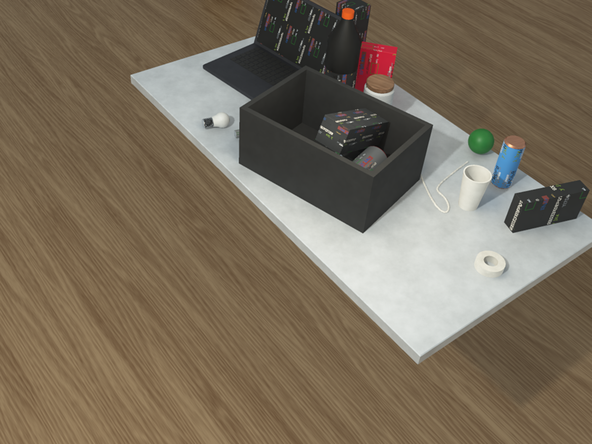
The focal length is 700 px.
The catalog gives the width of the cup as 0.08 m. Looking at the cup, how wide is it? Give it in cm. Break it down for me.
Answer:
Physical span: about 8.0 cm, as given
No estimate is needed, so the answer is 8.0 cm.
